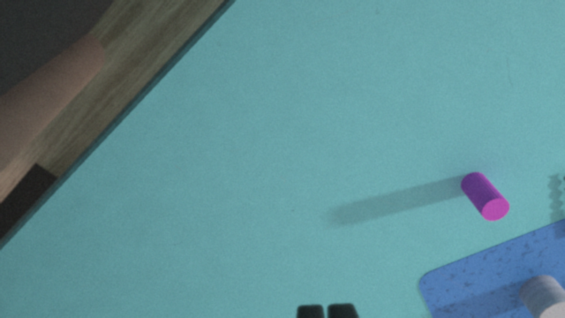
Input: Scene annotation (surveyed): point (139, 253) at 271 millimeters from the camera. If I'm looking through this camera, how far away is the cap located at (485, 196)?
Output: 239 millimeters
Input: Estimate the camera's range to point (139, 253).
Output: 271 millimeters
